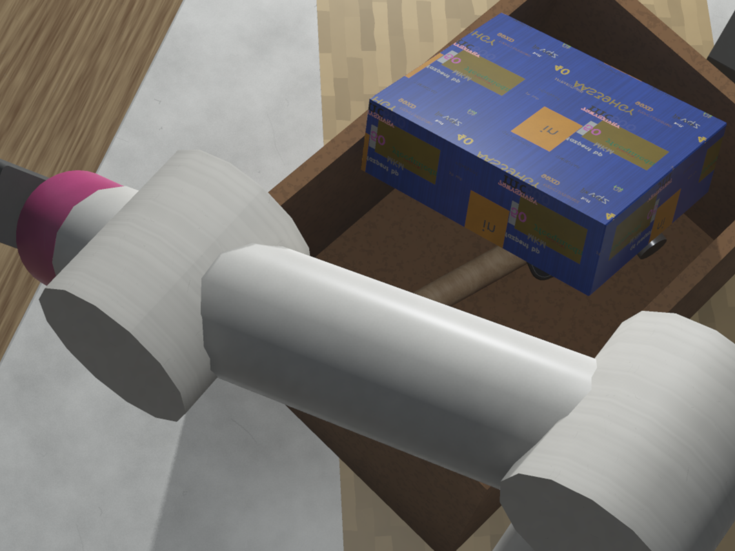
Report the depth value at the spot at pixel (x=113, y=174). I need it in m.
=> 1.475 meters
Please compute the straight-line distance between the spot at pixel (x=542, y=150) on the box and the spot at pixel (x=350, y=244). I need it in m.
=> 0.264 meters
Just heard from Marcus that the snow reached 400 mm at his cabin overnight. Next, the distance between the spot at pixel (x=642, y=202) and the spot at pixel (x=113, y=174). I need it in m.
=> 0.463 meters
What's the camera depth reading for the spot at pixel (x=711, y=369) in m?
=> 0.779 meters
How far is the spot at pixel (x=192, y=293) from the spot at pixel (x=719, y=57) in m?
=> 0.828 meters
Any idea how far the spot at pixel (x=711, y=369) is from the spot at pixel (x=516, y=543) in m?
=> 0.172 meters
